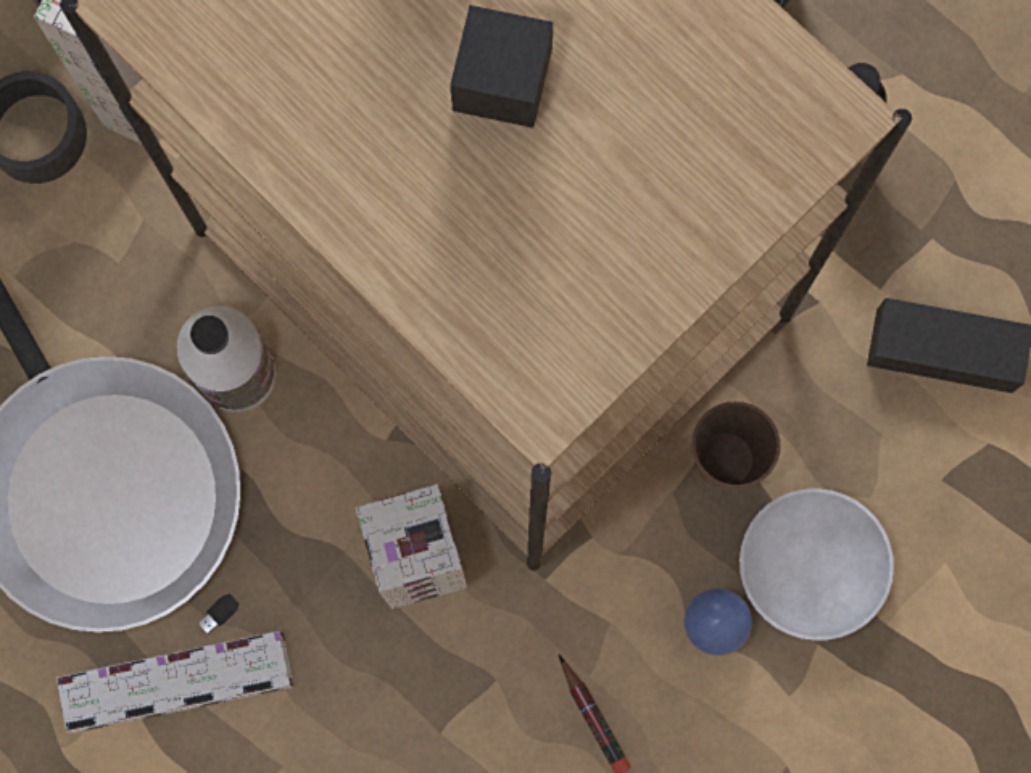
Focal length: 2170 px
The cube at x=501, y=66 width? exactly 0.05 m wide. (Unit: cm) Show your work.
True size = 5.0 cm, as given
There's nothing to calculate: the width is 5.0 cm.
